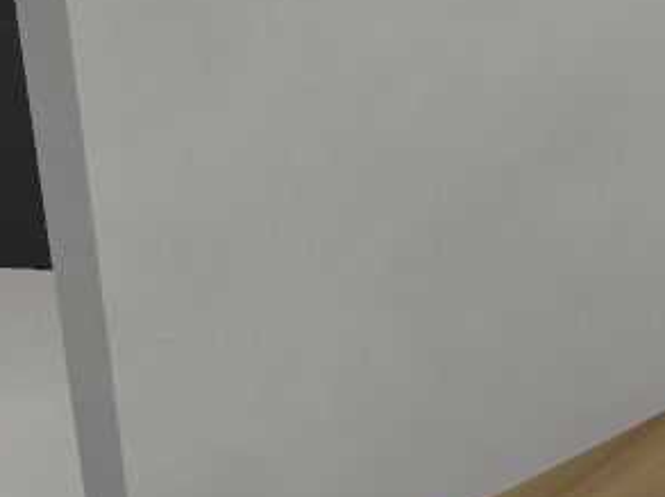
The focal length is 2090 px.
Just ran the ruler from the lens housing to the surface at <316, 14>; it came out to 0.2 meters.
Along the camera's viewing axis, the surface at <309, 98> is 0.205 meters out.
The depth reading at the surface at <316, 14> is 0.2 meters.
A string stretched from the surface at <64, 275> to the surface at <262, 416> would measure 0.028 meters.
